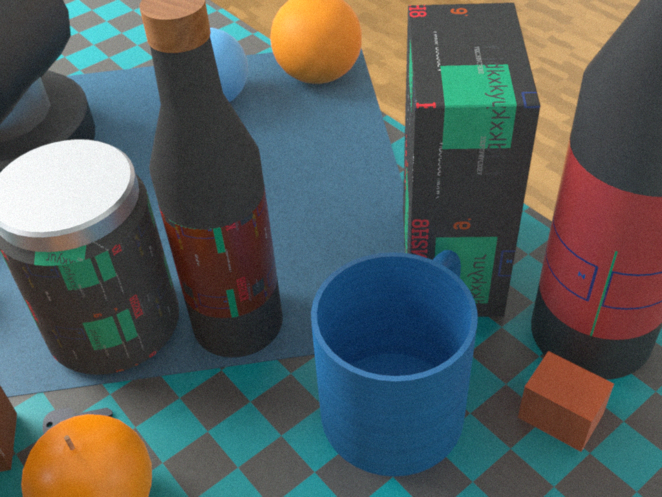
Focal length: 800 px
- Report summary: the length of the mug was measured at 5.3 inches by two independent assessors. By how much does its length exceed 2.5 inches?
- 2.8 inches
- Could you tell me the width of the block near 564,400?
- 1.8 inches
